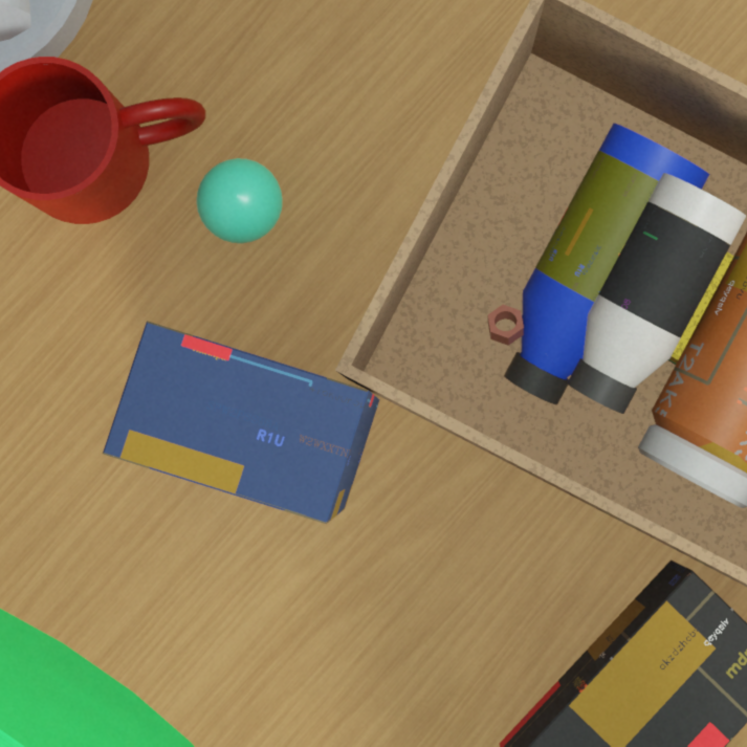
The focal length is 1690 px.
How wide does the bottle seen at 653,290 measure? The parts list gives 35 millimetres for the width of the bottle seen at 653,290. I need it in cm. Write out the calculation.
Actual size = 3.5 cm (from the question)
No estimate is needed, so the answer is 3.5 cm.
